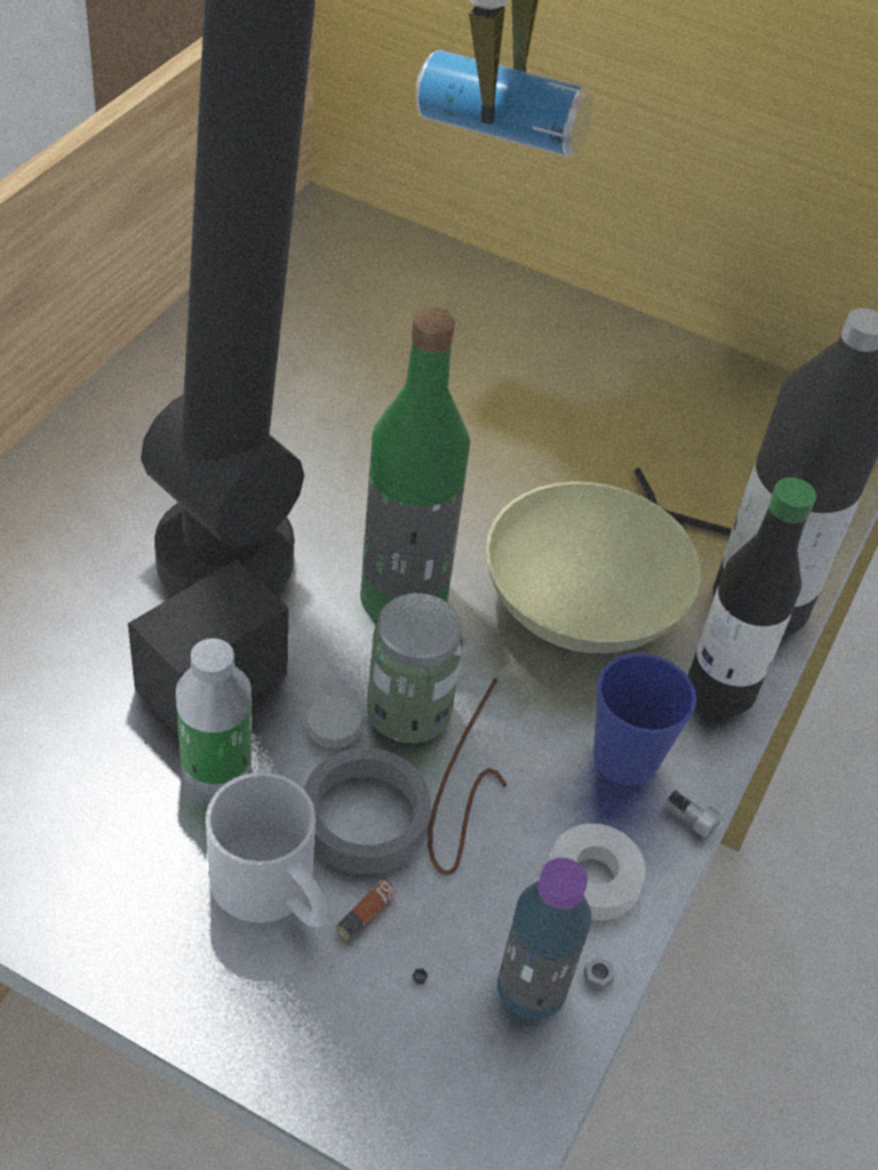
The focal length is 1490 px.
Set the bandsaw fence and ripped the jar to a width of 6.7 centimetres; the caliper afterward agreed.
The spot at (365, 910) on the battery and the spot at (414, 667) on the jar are 18.1 centimetres apart.
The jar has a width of 6.7 centimetres.
